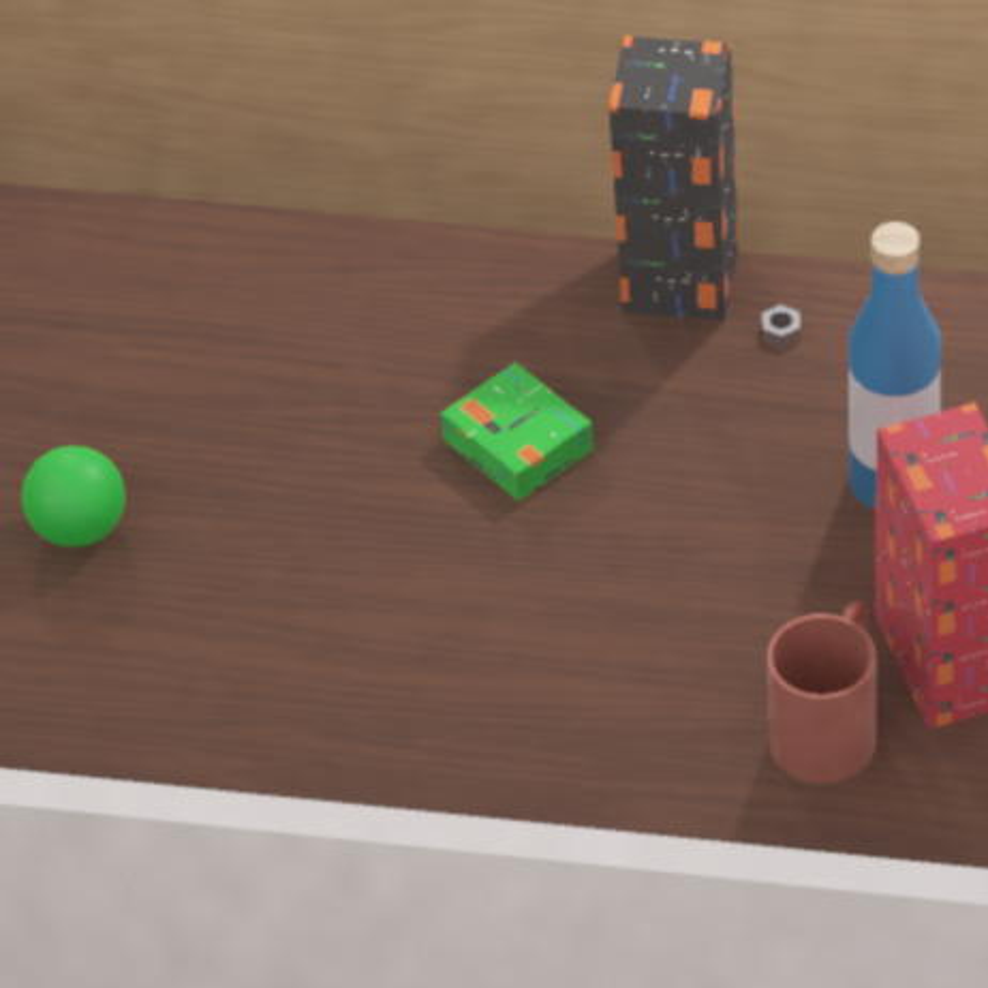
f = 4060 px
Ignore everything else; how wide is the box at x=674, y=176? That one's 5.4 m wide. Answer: That 5.4 m doesn't fit this picture. I'd estimate 0.08 m.
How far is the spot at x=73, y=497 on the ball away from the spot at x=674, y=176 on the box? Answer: roughly 0.45 m
